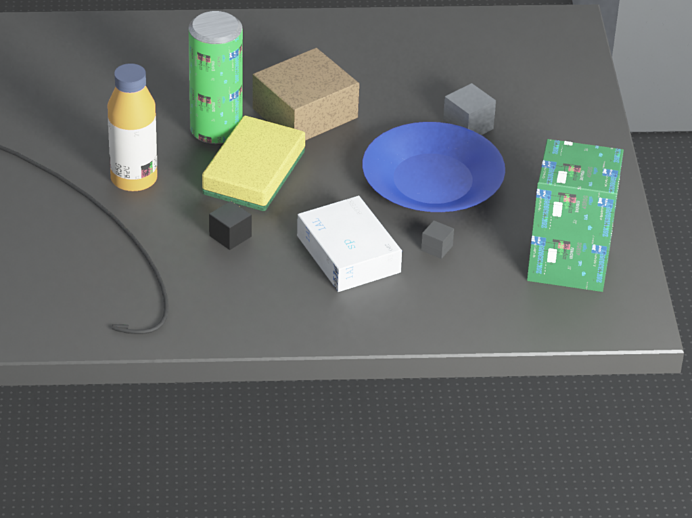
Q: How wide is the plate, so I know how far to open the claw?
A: Around 0.14m
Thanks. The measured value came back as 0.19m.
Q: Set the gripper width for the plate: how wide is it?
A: 0.19m
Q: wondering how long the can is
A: Around 0.19m
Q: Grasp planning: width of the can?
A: Around 0.07m
